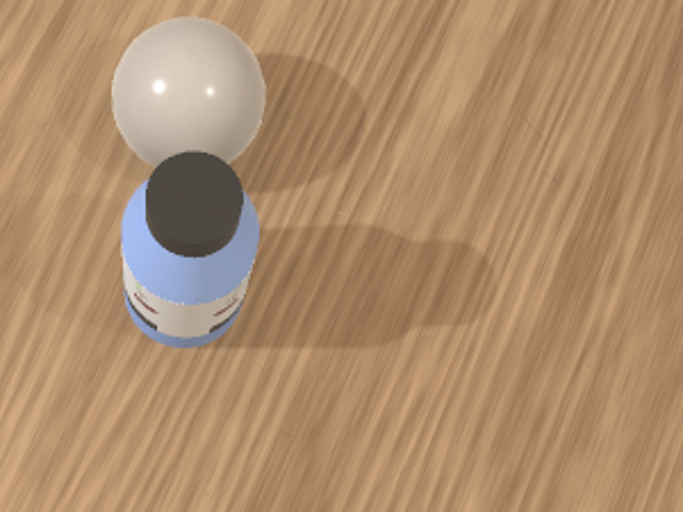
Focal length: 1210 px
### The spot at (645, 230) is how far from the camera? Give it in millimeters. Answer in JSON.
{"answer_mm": 495}

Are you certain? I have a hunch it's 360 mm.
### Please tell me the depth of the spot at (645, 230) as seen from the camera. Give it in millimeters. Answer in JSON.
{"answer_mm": 495}

